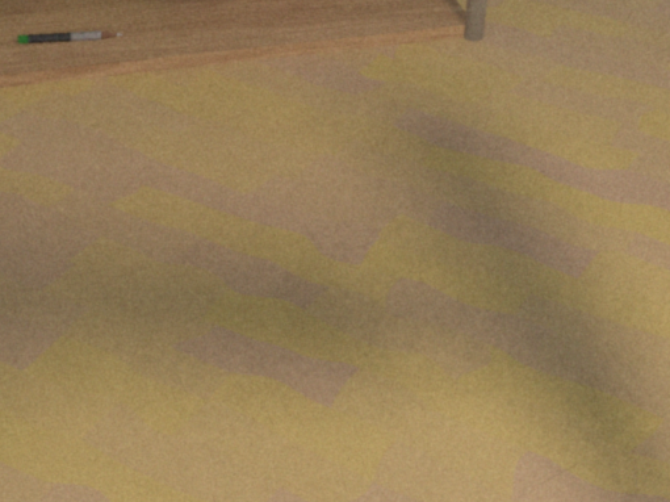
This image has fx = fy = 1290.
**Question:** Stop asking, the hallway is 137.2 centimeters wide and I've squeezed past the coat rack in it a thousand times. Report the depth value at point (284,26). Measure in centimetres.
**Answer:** It's 123.5 cm away.

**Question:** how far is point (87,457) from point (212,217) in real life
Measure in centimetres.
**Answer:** Close to 26.8 cm.

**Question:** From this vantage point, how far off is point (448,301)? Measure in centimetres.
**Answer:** Approximately 92.6 cm.

